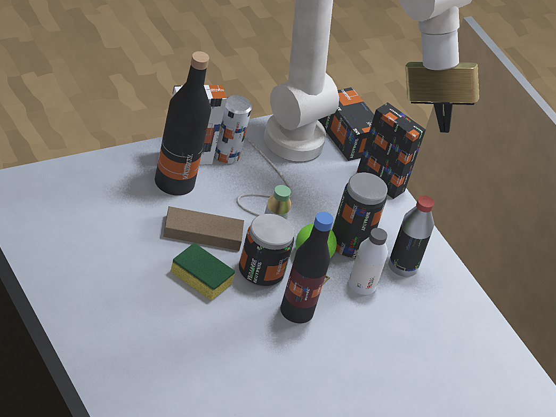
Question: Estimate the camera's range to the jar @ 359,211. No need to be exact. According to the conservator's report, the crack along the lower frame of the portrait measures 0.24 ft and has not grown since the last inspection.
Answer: Approximately 10 ft.

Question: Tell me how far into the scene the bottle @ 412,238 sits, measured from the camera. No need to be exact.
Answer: About 10 ft.

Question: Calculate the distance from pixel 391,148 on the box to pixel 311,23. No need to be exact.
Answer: ~1 ft

